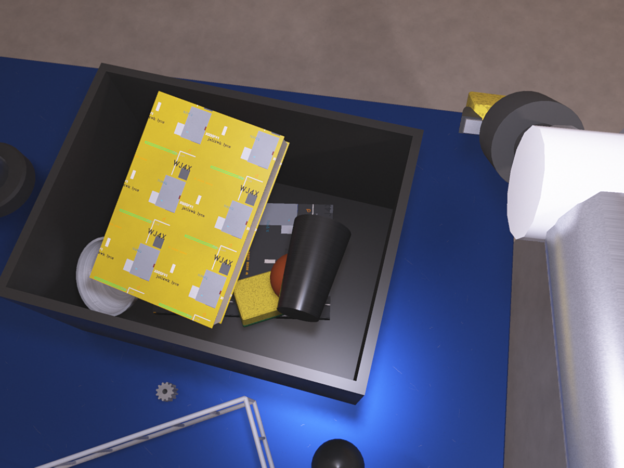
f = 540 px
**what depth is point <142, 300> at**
Roughly 0.783 meters from the viewpoint.

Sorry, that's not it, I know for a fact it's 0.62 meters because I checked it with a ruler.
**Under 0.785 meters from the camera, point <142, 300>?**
Yes

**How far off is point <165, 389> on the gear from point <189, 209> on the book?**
Straight line: 0.223 meters.

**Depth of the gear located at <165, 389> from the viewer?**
Depth: 0.577 meters.

